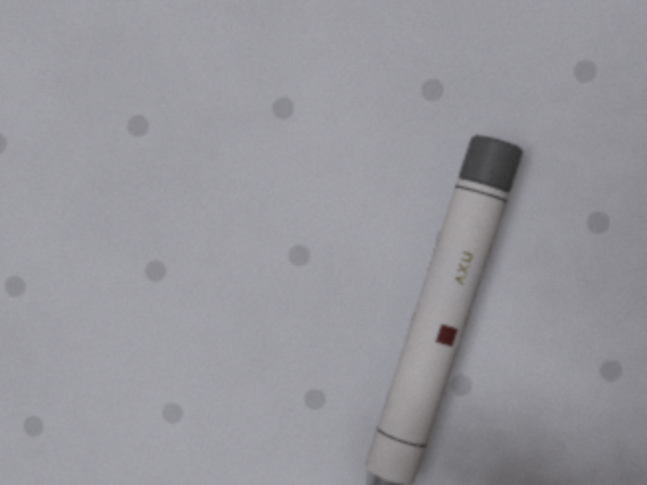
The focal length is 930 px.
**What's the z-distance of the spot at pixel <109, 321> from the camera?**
296 mm

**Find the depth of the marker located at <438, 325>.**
280 mm

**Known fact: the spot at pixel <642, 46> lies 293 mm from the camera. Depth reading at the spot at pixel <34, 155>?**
294 mm

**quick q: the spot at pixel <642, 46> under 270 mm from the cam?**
No

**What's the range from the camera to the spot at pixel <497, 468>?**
297 mm

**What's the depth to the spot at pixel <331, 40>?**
293 mm

